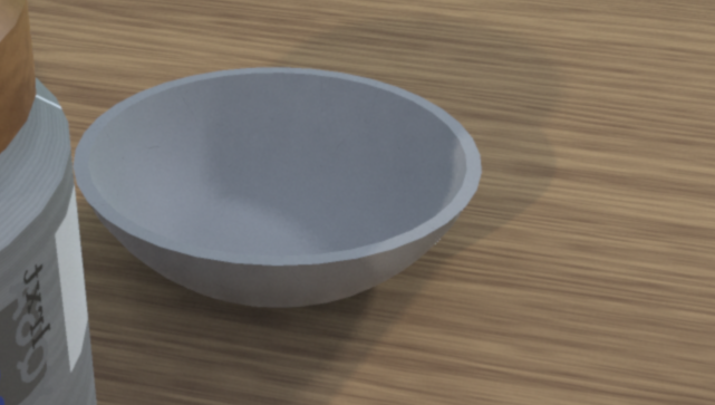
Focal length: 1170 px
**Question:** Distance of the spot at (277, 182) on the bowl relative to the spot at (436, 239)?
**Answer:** 5.9 cm

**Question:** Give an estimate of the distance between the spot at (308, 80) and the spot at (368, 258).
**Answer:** 7.6 cm

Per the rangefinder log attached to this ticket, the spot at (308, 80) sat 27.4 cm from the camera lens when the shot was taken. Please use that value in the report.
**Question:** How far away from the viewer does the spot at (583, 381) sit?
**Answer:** 22.1 cm

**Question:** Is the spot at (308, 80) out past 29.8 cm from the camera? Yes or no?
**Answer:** no

